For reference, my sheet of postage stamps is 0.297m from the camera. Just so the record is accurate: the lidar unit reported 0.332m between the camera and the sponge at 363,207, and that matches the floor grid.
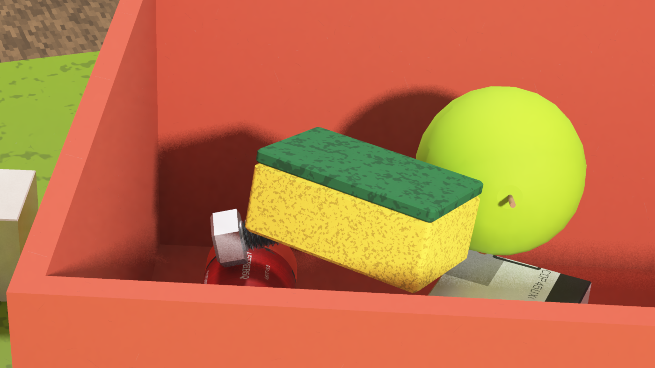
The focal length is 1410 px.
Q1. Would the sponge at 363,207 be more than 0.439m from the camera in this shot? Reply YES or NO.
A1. NO.

